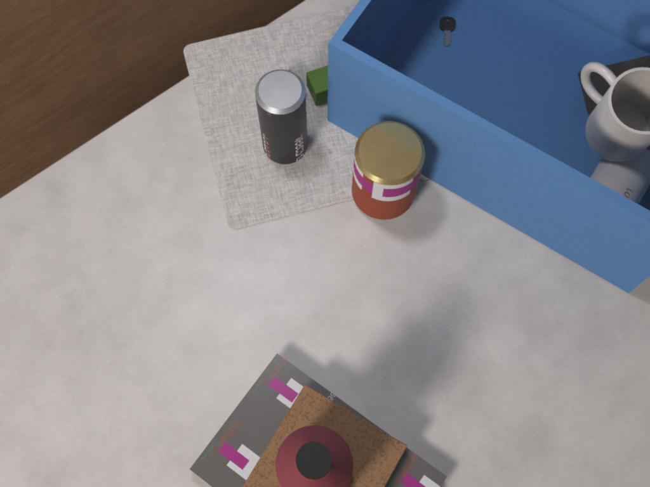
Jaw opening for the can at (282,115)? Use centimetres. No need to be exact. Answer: ~5 cm
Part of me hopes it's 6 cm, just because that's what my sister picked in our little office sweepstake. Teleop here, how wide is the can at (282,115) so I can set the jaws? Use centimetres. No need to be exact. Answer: ~5 cm
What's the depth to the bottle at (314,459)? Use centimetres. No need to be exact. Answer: ~71 cm
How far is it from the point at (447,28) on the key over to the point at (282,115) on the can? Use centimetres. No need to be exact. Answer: ~29 cm
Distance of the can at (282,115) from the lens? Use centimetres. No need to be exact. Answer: ~89 cm
